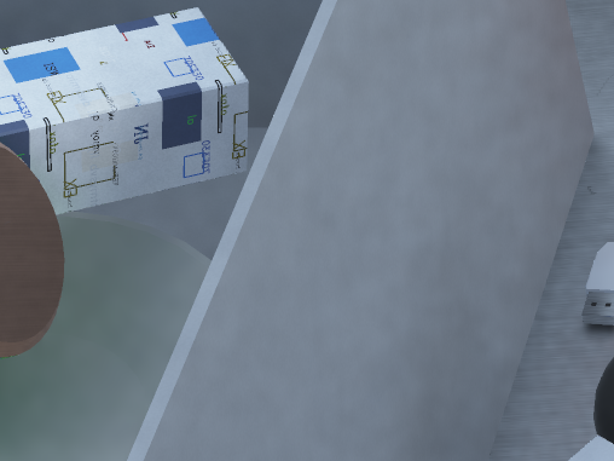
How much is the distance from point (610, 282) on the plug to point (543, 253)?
Estimated: 0.029 m.

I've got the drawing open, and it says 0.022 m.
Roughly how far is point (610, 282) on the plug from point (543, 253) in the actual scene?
It's 0.022 m.

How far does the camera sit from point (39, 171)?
0.87 m from the camera.

